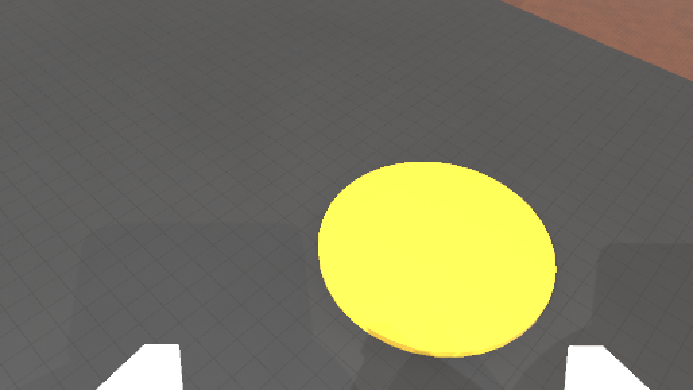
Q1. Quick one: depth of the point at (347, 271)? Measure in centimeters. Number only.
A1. 22

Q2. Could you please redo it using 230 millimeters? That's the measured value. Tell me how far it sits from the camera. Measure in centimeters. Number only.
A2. 23

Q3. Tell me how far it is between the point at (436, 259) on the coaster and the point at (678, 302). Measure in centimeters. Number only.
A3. 10.9

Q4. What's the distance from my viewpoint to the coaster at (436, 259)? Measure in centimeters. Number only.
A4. 23.5

